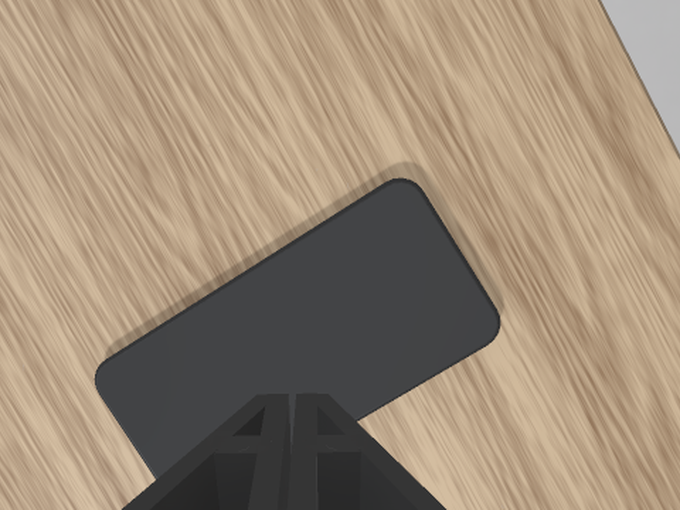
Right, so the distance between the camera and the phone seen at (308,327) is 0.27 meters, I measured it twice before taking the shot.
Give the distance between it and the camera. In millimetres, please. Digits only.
270

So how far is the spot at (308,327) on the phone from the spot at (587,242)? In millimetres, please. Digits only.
122

